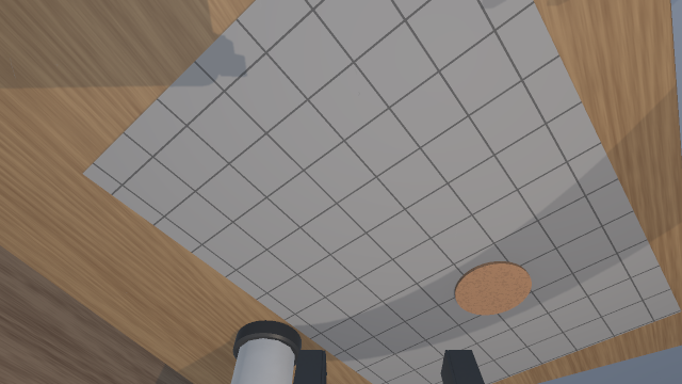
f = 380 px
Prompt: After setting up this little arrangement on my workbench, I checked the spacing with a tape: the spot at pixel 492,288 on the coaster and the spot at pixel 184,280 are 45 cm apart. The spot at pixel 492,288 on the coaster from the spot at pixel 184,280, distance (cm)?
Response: 45 cm

